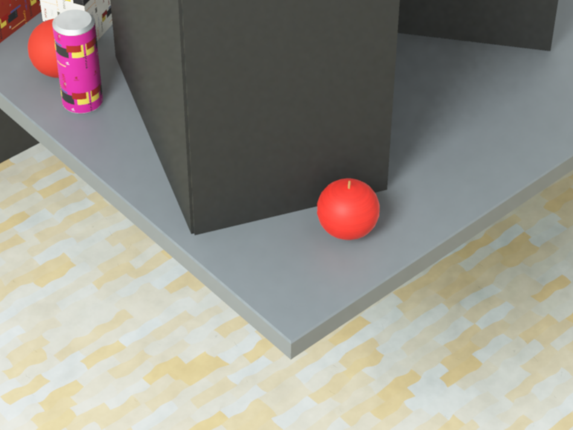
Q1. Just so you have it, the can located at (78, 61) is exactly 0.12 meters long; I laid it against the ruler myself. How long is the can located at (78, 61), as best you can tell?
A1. 0.12 meters

